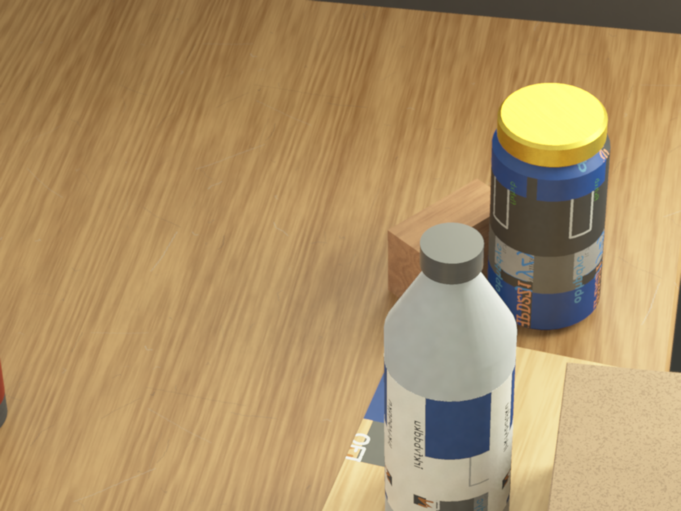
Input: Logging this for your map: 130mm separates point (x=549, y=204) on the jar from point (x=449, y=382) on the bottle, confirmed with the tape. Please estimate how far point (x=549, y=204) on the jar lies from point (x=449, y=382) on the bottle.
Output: 130mm
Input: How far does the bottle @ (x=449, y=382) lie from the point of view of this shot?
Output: 863mm
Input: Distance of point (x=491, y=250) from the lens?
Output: 1005mm
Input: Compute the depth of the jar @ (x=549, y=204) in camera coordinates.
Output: 967mm
